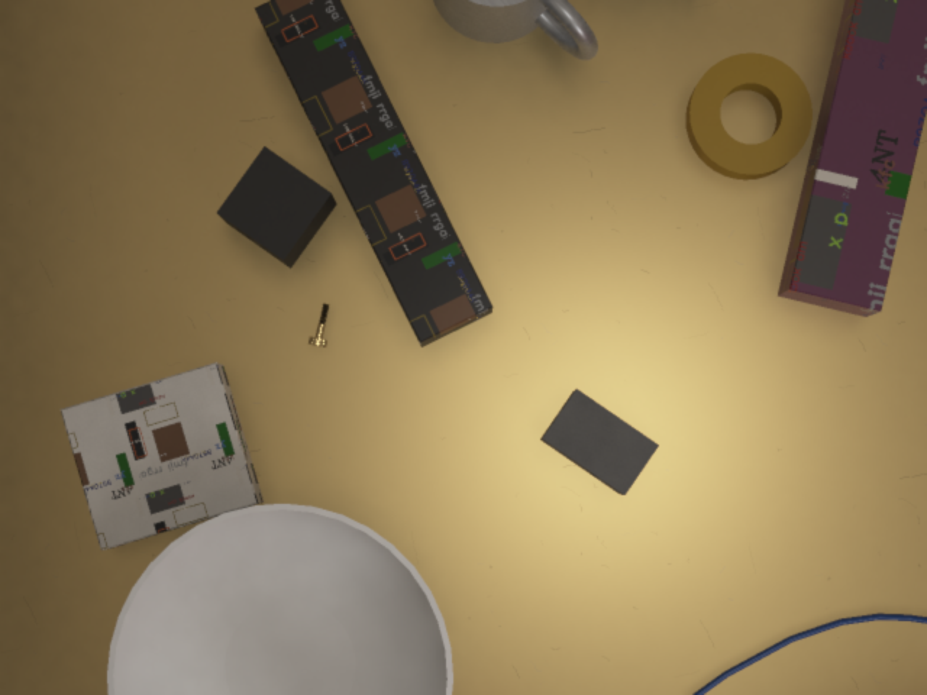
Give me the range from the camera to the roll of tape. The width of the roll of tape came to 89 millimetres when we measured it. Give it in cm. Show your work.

Actual size ≈ 8.9 cm, as given
Endpoints: (703, 161), (793, 71)
Size in pixels = √((793 - 703)² + (161 - 71)²) = 127 px
Focal length ≈ 1930 px
Depth = focal length × actual size / size in pixels = 1930 × 8.9 / 127 = 135.3 cm
